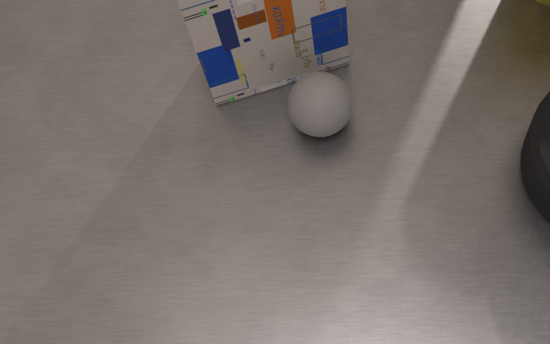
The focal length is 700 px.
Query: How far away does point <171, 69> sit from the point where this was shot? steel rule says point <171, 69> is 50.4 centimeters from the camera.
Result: 50.4 centimeters
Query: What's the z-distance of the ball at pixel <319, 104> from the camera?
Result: 43 centimeters
